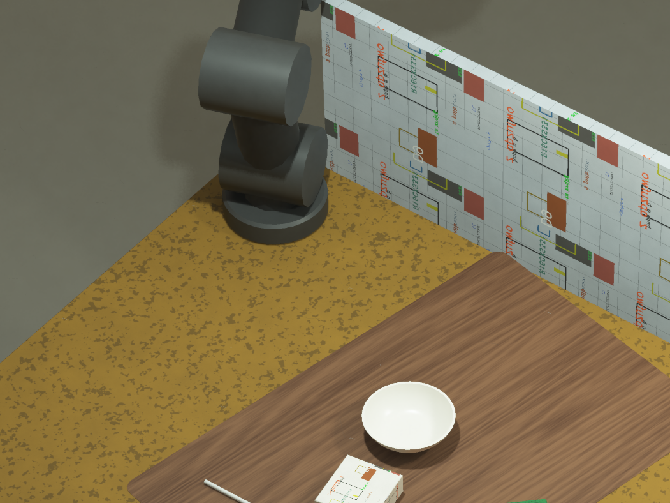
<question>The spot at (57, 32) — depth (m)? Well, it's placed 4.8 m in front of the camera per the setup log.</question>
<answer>According to the information above, 4.8 m.</answer>
